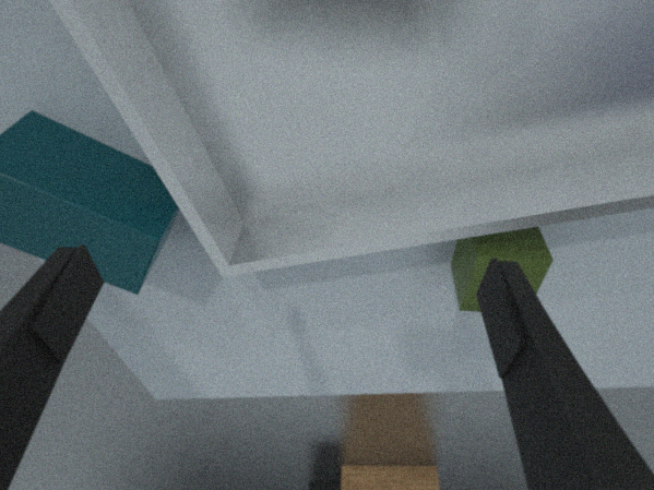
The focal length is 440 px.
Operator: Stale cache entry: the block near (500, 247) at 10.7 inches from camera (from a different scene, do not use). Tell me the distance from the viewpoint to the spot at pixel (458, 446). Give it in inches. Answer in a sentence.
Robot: The spot at pixel (458, 446) sits 80.9 inches from the camera.
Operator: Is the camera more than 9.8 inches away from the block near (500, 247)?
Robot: no
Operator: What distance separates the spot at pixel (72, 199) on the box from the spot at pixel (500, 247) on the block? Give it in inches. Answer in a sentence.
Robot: Between the spot at pixel (72, 199) on the box and the spot at pixel (500, 247) on the block, the distance is 7.8 inches.
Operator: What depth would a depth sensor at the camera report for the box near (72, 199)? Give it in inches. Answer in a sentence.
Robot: The camera depth at the box near (72, 199) is 7.5 inches.
